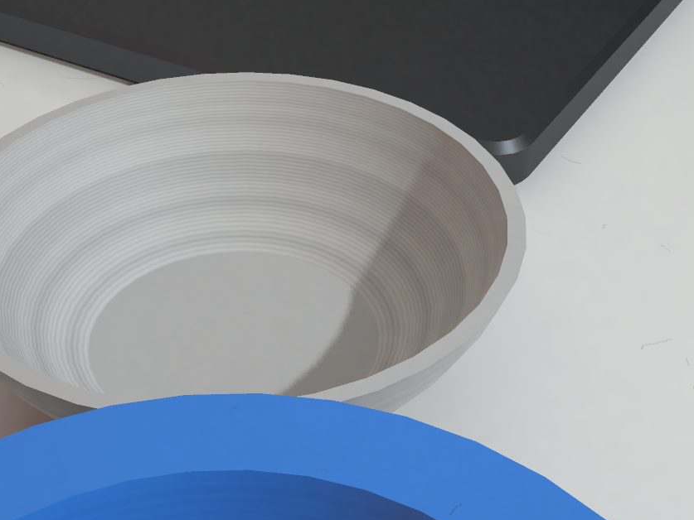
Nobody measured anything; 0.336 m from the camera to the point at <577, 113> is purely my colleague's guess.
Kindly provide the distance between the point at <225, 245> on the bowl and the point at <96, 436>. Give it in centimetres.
10.6
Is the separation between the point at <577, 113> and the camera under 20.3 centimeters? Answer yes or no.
no
